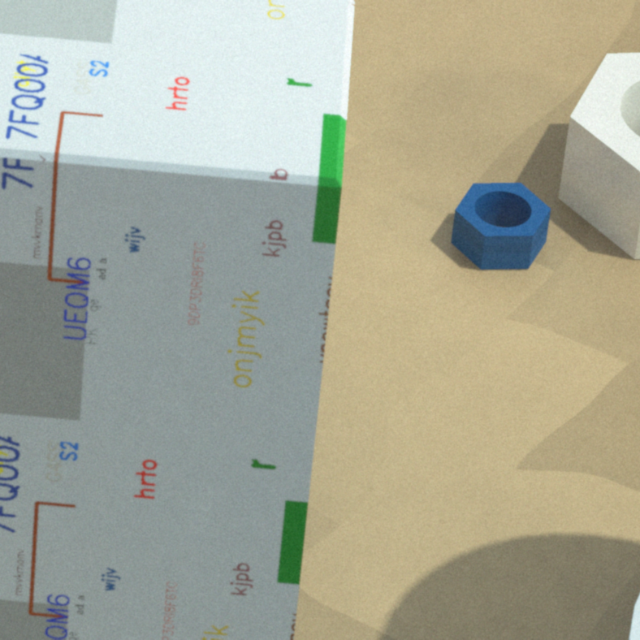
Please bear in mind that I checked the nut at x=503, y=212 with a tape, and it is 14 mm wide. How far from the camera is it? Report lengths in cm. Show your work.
Actual size = 1.4 cm (from the question)
Edge pixels: (453, 226), (547, 226)
Size in the image = 547 - 453 = 94 px
Focal length ~ 4740 px
Depth = focal length * actual size / size in the image = 4740 * 1.4 / 94 = 70.6 cm
